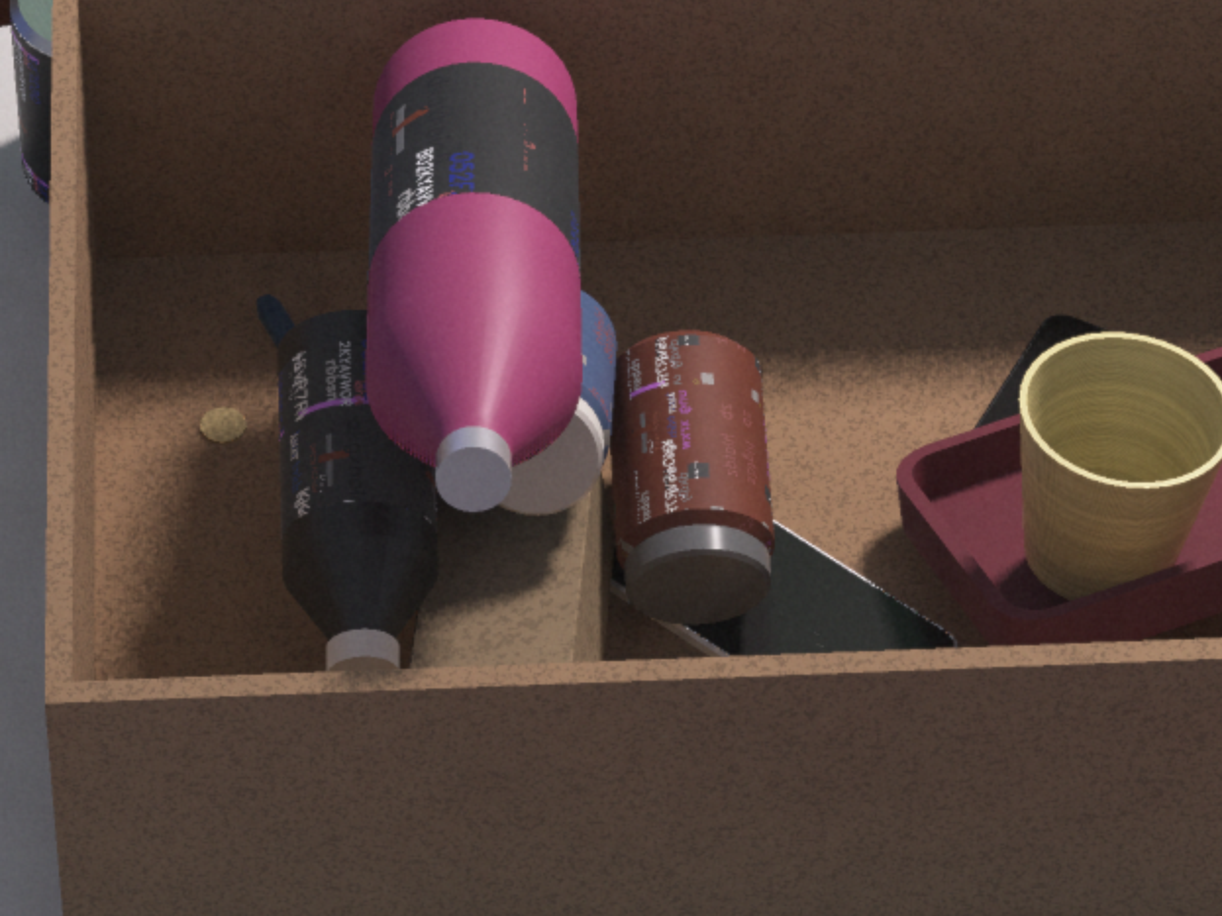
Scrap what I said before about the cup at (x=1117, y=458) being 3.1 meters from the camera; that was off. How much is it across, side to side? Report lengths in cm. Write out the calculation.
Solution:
Distance ≈ 323.2 cm
Opposite edges: (1022, 465), (1219, 465)
Apparent size = 1219 - 1022 = 197 px
Focal length ≈ 7760 px
True size = distance · apparent size / focal length = 323.2 · 197 / 7760 = 8.2 cm
